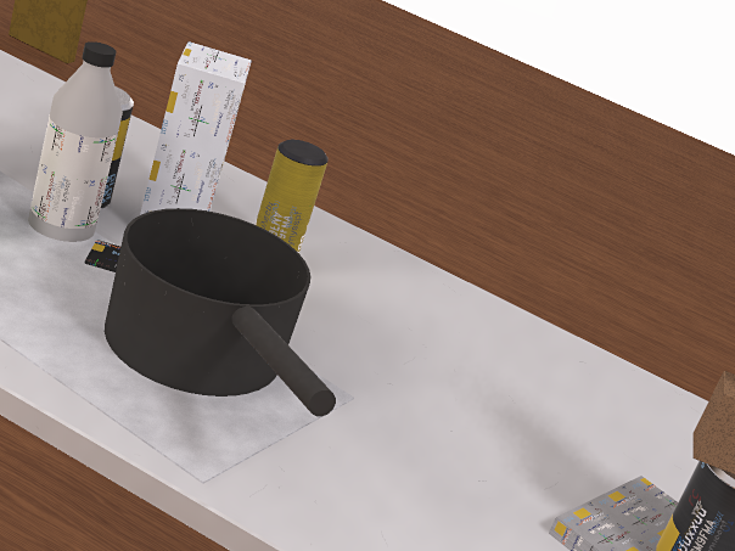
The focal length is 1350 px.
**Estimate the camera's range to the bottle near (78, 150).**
Looks like 50.9 in.

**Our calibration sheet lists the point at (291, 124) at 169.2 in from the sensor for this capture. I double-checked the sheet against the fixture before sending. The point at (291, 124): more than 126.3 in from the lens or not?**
Yep

